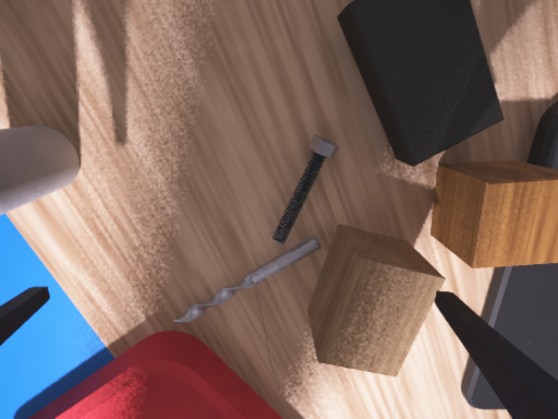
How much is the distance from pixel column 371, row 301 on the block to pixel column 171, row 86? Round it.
4 in
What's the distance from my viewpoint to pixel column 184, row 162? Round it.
5 in
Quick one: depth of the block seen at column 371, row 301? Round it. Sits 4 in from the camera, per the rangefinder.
4 in
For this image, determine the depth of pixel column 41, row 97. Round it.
4 in
